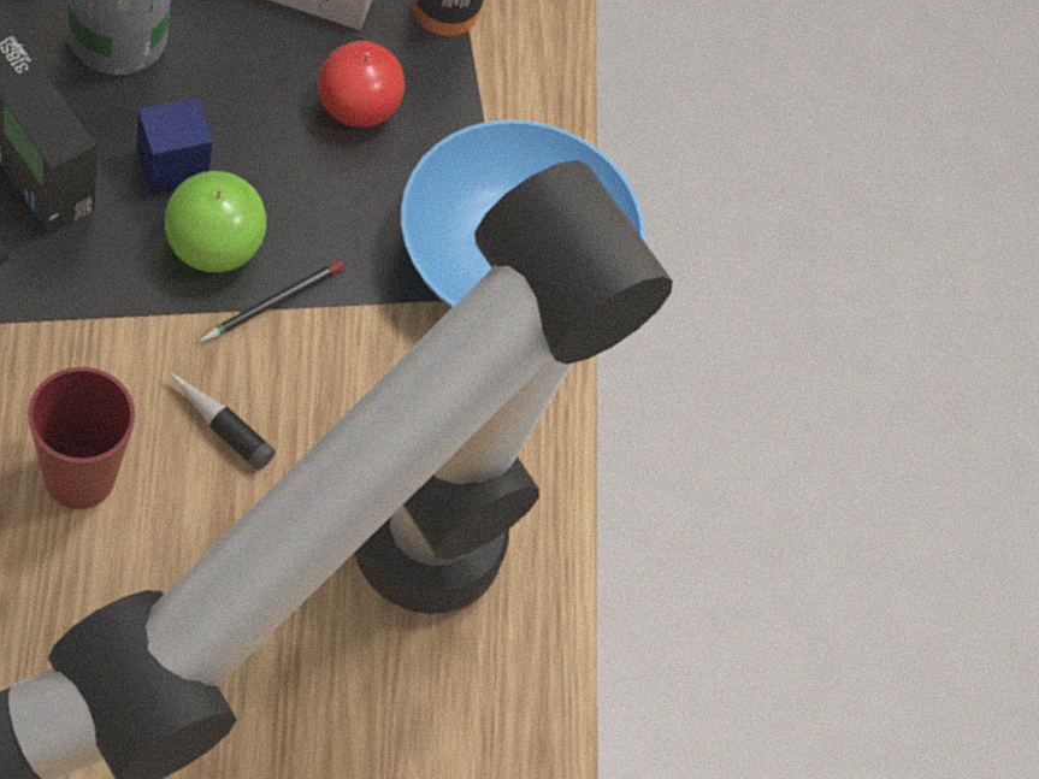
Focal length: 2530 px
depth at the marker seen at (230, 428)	5.6 ft
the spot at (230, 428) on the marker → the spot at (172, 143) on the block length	0.7 ft
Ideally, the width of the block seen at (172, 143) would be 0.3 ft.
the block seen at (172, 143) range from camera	5.8 ft
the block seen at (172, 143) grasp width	0.2 ft
